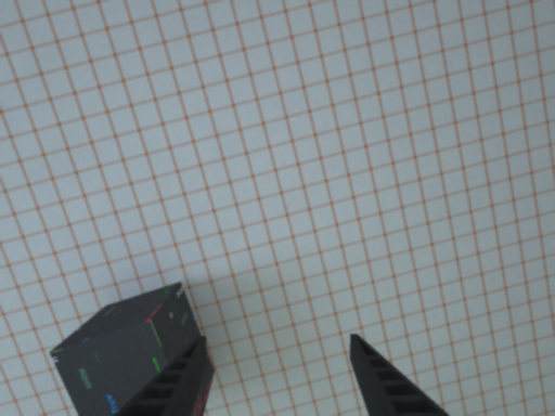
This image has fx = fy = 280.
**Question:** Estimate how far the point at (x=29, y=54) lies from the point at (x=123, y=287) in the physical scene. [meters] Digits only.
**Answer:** 0.255

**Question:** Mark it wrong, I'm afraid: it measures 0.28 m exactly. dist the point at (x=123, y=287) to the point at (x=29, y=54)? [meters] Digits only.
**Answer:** 0.28

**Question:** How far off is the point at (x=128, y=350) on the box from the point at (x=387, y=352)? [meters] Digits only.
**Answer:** 0.309

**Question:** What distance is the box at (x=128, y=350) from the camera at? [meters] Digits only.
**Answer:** 0.257

